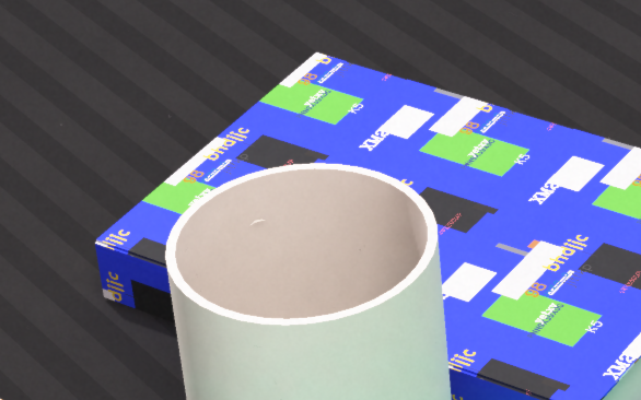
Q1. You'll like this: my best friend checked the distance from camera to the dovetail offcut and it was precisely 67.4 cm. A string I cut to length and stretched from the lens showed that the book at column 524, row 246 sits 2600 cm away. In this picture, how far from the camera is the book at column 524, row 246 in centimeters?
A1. That 2600 cm doesn't fit this picture. I'd estimate 106.1 cm.

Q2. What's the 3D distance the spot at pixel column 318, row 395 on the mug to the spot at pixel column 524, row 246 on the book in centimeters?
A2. Approximately 16.6 cm.

